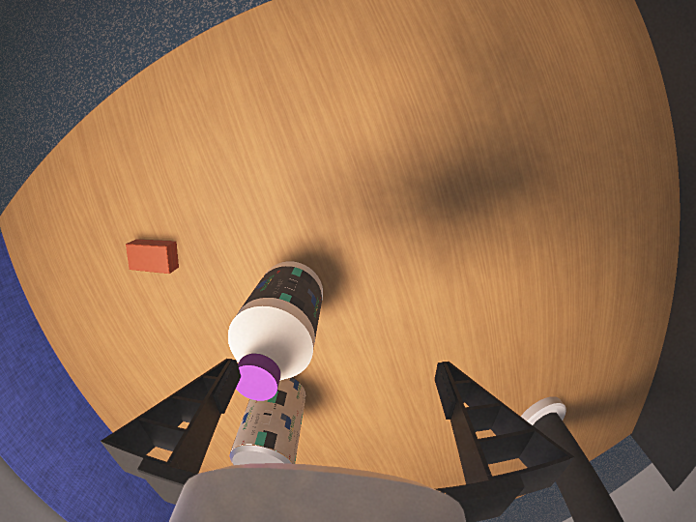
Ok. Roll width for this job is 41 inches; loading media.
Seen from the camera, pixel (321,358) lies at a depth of 13 inches.
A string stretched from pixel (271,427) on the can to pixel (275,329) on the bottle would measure 5 inches.
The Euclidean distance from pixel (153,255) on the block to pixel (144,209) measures 2 inches.
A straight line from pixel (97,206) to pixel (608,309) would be 28 inches long.
